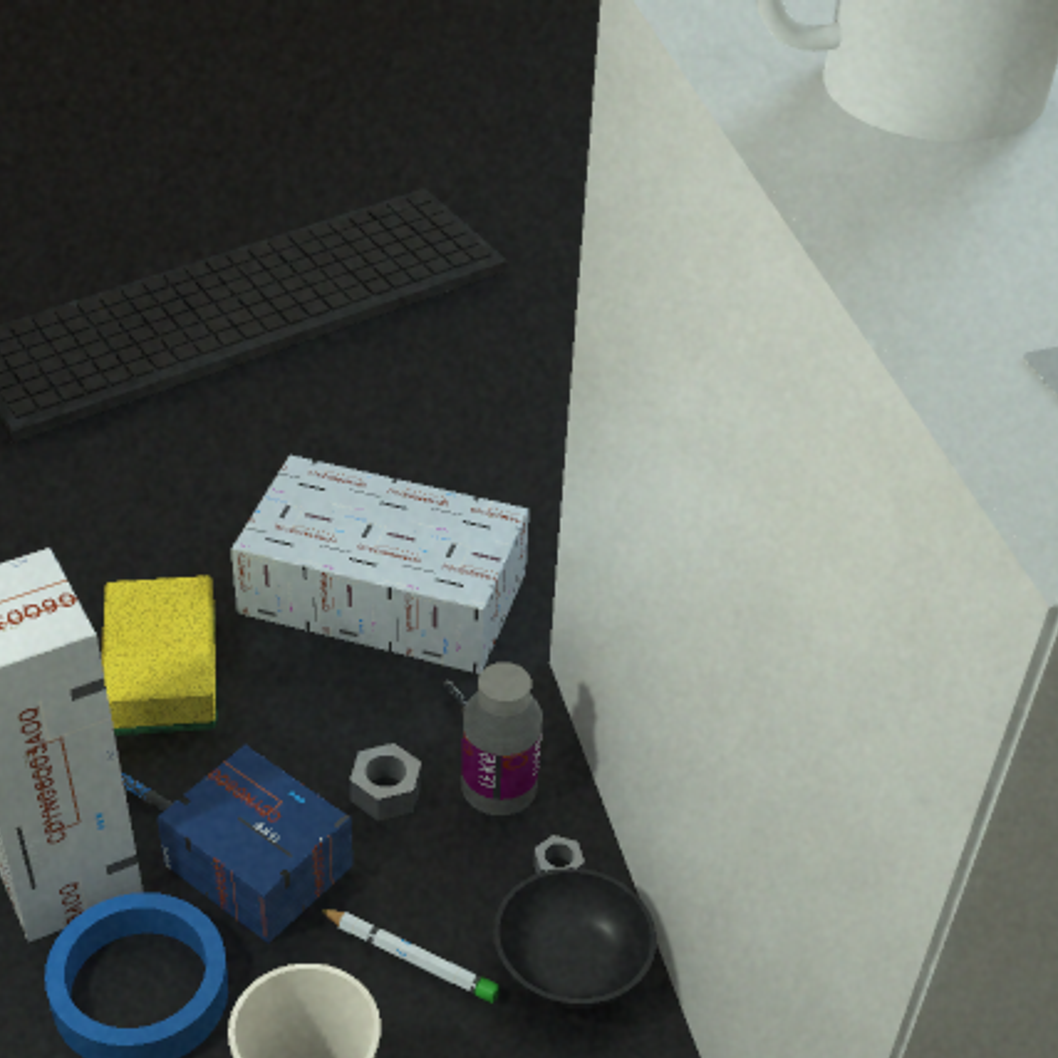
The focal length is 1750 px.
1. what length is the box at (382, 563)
approx. 0.178 metres
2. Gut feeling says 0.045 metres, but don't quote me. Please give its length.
approx. 0.178 metres
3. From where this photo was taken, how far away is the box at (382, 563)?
approx. 1.109 metres
